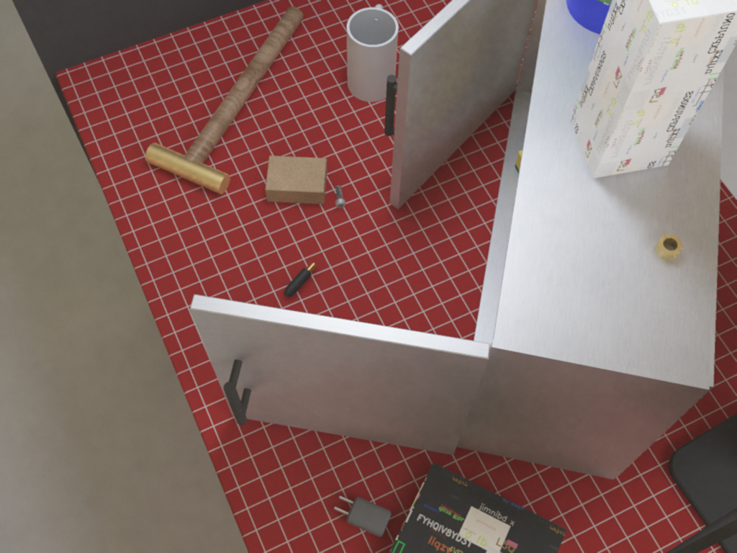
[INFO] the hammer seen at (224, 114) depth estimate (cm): 116.1
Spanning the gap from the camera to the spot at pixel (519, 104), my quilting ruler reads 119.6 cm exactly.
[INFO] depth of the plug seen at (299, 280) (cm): 106.4
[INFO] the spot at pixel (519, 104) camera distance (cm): 119.6
